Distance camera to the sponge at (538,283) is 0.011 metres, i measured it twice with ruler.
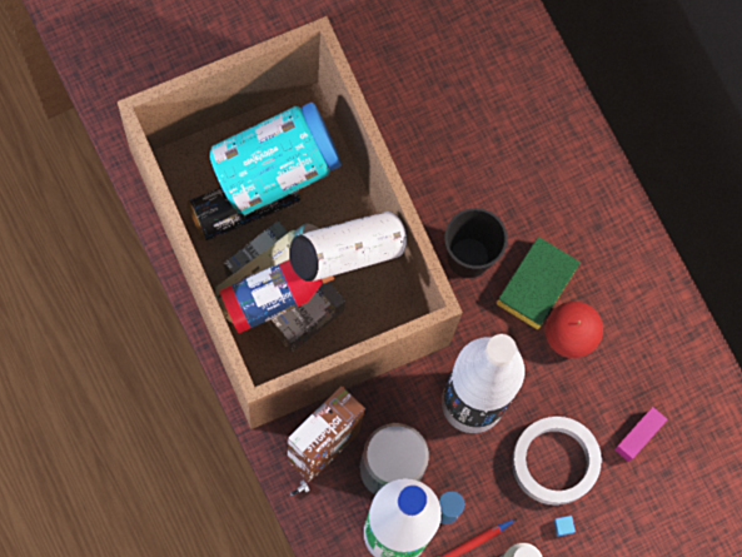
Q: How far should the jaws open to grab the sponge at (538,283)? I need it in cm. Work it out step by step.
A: 0.011 metres can't be right, so I'll go by the picture.
Depth ≈ 221.4 cm
Endpoints: (516, 269), (559, 296)
Size in the image = √((559 - 516)² + (296 - 269)²) = 51 px
Focal length ≈ 1850 px
Physical size = depth · size in the image / focal length = 221.4 · 51 / 1850 = 6.1 cm
